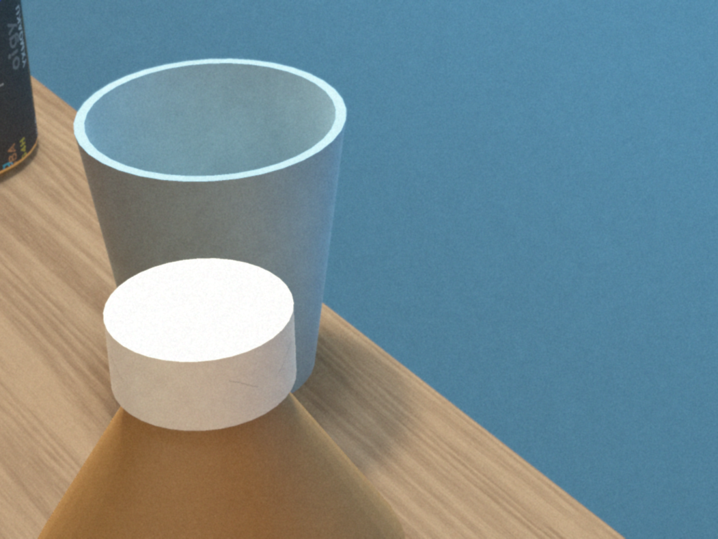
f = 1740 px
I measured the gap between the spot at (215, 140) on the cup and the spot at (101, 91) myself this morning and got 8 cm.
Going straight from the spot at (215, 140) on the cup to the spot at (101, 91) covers 8 cm.
